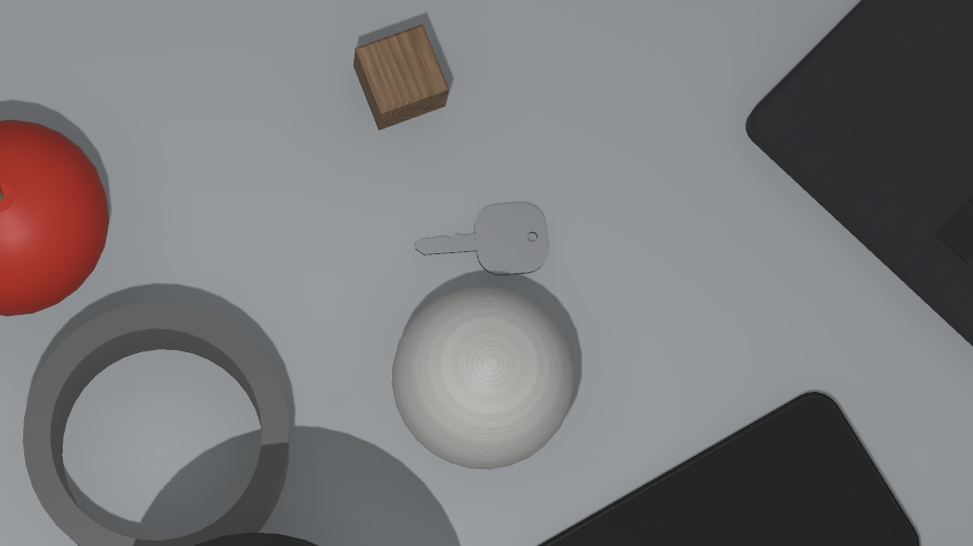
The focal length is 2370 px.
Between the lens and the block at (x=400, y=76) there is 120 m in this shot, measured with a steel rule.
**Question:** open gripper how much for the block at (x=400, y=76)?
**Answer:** 0.031 m

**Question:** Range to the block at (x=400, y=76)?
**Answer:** That 120 m doesn't fit this picture. I'd estimate 0.903 m.

